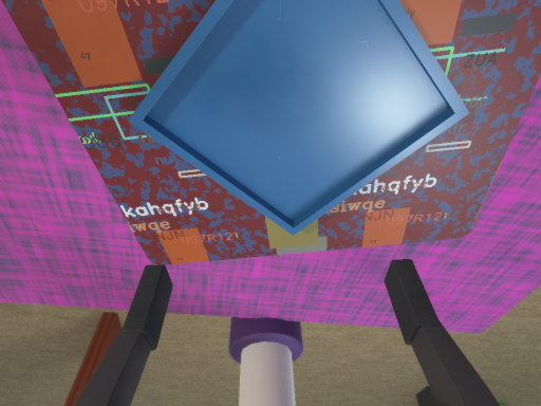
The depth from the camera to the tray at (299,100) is 0.19m.
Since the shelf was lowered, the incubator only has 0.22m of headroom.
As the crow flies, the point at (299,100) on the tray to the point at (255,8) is 0.05m.
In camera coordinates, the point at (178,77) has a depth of 0.18m.
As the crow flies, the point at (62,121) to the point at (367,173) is 0.2m.
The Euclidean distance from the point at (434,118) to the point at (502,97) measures 0.04m.
